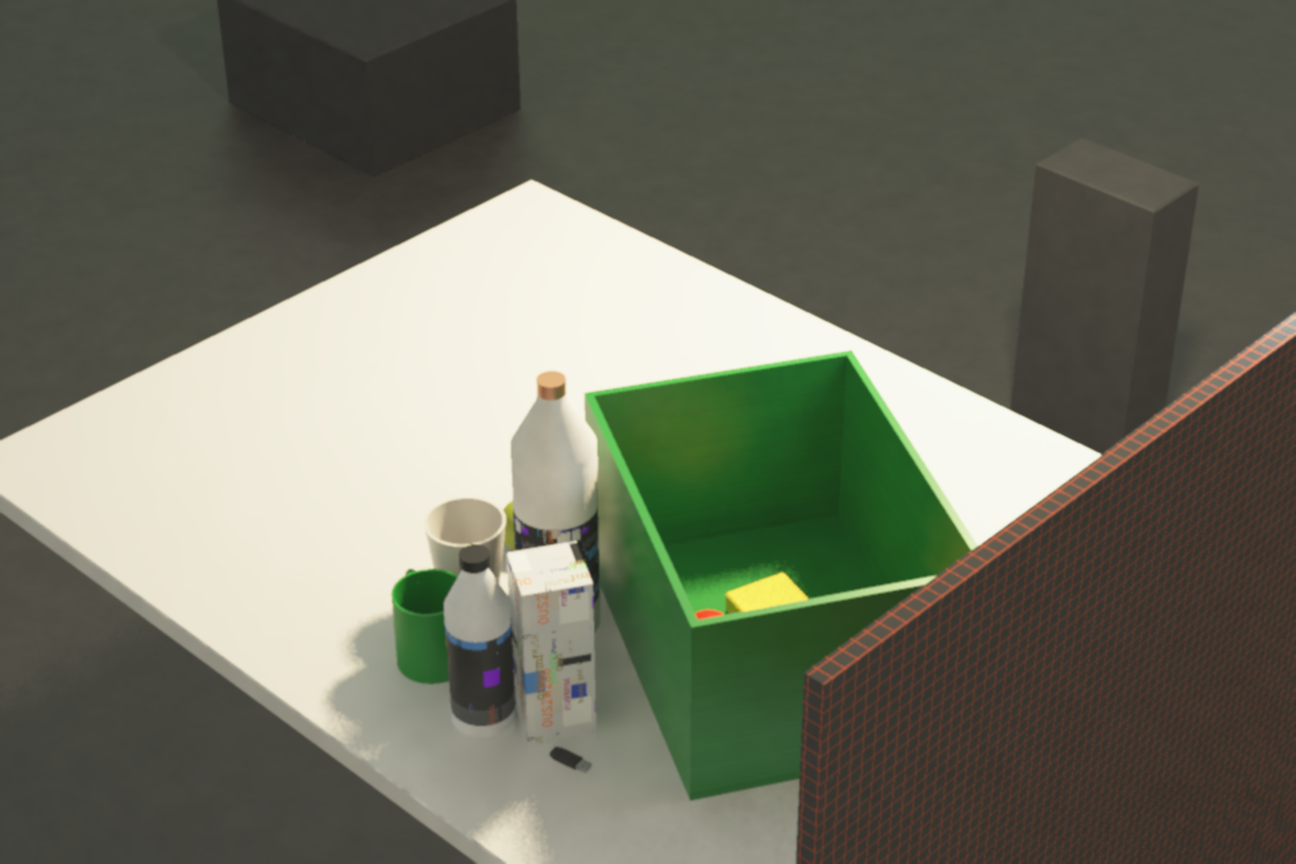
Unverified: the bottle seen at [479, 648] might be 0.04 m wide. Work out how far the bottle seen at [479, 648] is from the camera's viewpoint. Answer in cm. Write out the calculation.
True size: about 6.3 cm
Opposite edges: (447, 642), (512, 638)
Size in the image = sqrt((512 - 447)^2 + (642 - 638)^2) = 65 px
Focal length: about 2320 px
Distance = focal length * true size / size in the image = 2320 * 6.3 / 65 = 224.9 cm
